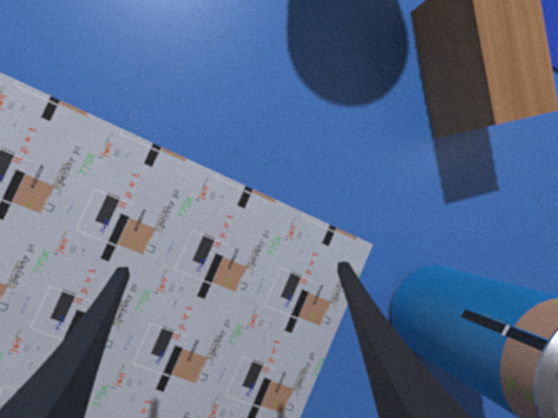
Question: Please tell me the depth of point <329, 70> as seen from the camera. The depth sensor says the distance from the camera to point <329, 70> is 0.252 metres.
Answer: 0.252 metres.

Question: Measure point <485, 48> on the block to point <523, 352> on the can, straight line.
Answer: 0.158 metres.

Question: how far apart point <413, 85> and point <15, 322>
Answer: 0.29 metres.

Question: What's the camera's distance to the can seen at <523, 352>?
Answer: 0.17 metres.

